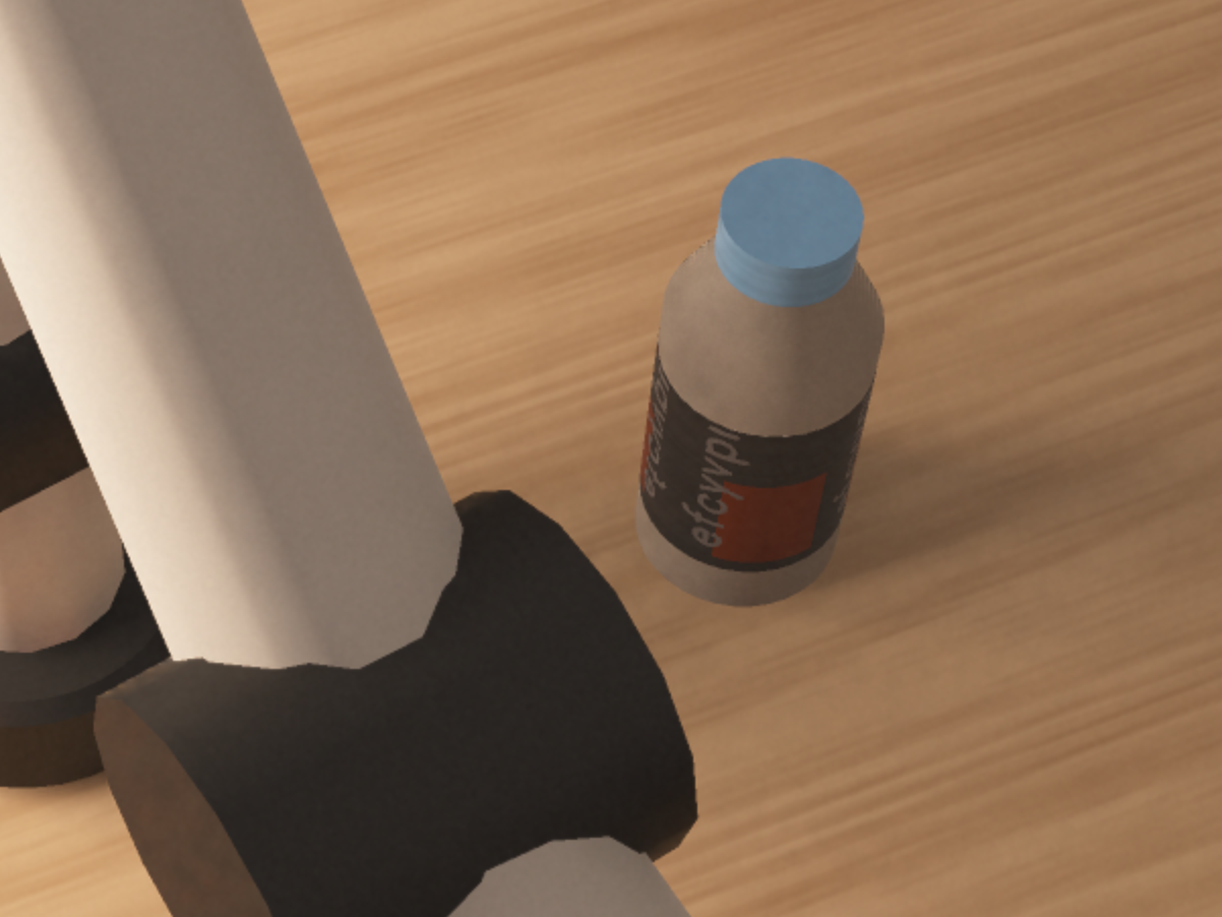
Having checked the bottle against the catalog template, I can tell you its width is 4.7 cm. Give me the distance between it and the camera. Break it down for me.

Physical span ≈ 4.7 cm (from the question)
Edge pixels: (655, 360), (866, 402)
Span in the image = sqrt((866 - 655)^2 + (402 - 360)^2) = 215 px
Focal length ≈ 3110 px
Depth = focal length * physical span / span in the image = 3110 * 4.7 / 215 = 68.0 cm
